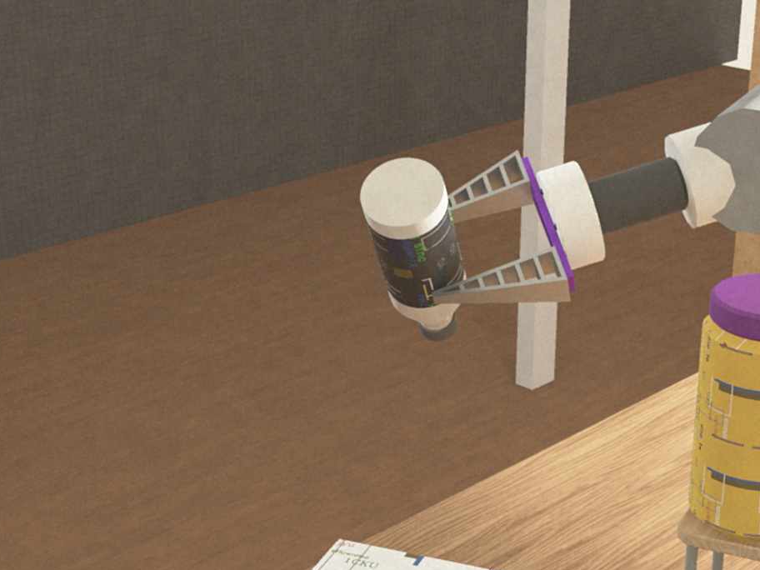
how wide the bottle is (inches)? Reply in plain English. Just about 2.3 inches.
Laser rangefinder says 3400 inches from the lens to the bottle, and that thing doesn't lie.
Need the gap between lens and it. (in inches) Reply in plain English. 3400 inches can't be right. It looks like about 46.5 inches.
